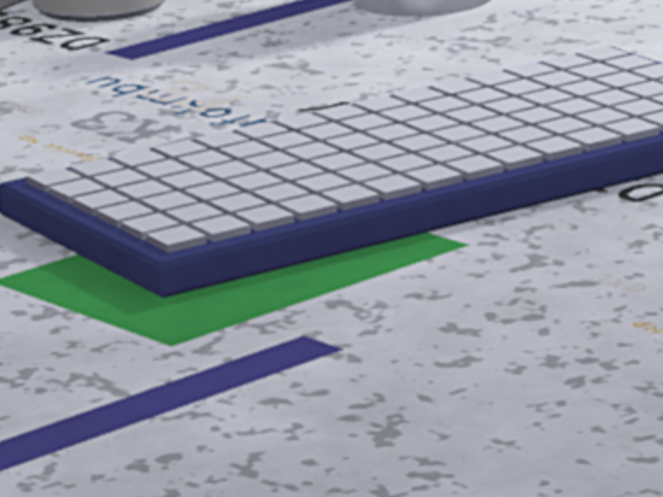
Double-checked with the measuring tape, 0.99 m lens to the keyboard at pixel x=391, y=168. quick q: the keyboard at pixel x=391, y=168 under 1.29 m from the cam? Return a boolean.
True
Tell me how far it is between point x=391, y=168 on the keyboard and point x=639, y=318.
0.12 m.
